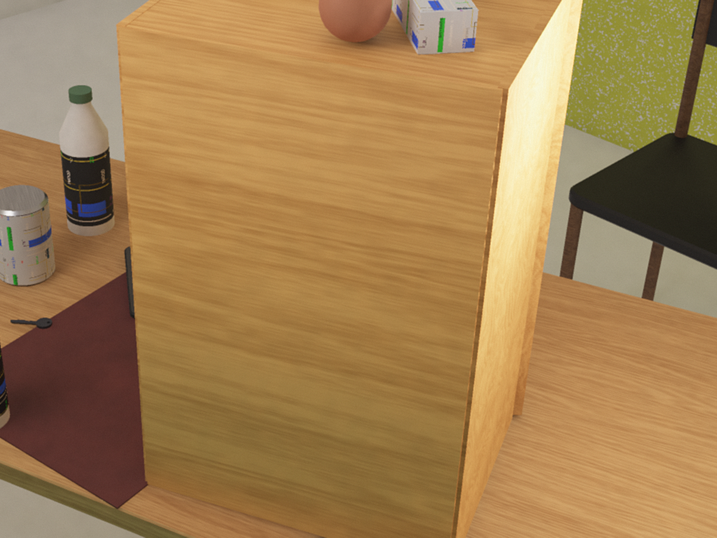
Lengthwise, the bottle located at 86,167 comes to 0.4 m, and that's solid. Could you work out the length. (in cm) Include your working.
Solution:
Actual span = 40.0 cm (as stated)
There's nothing to calculate: the length is 40.0 cm.
